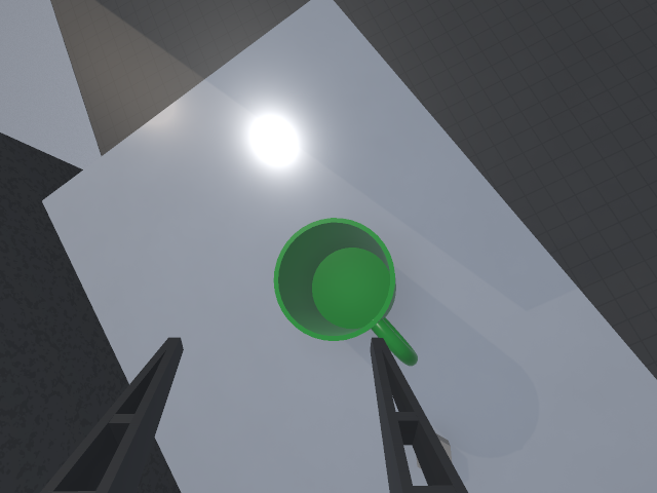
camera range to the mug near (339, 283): 33 cm
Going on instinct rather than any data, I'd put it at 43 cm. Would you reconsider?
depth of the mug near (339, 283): 33 cm
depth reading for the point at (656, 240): 30 cm
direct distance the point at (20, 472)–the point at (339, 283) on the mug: 51 cm
